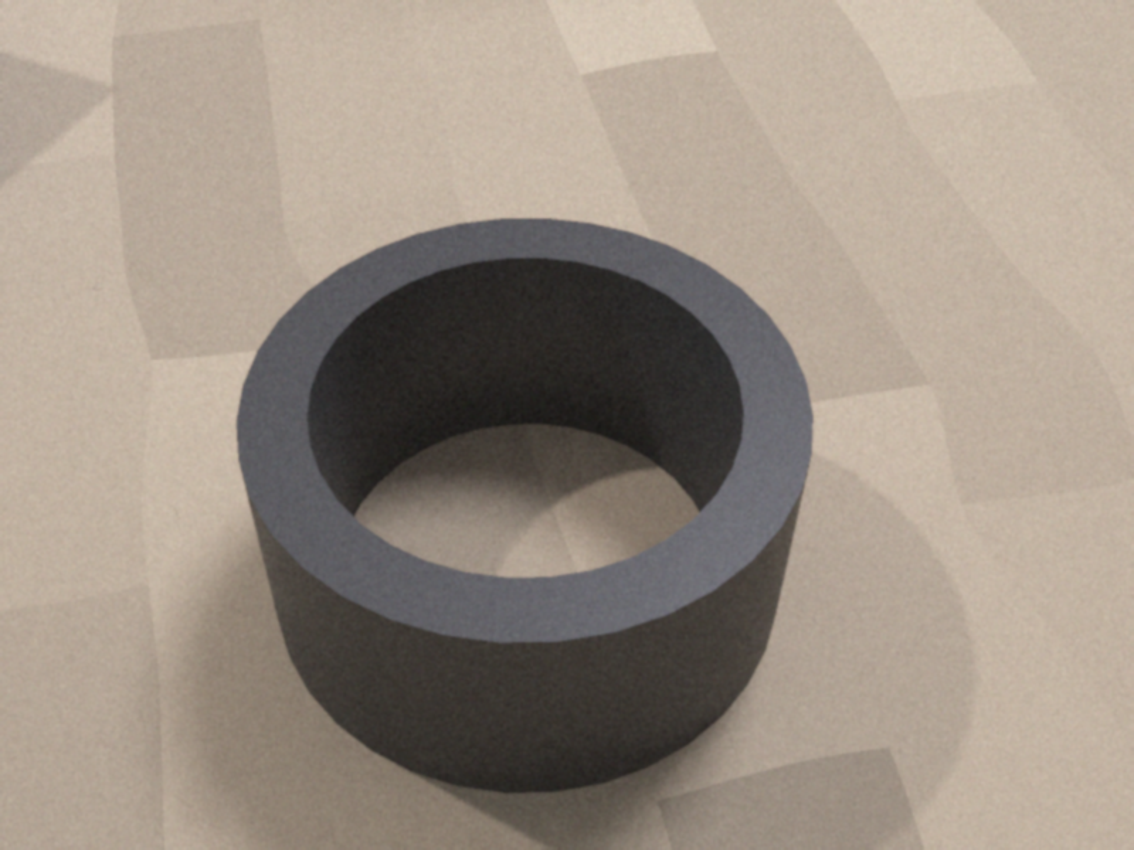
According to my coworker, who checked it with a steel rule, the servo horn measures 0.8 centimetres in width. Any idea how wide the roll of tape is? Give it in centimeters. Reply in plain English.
In reality, the roll of tape is 9.6 centimetres wide.

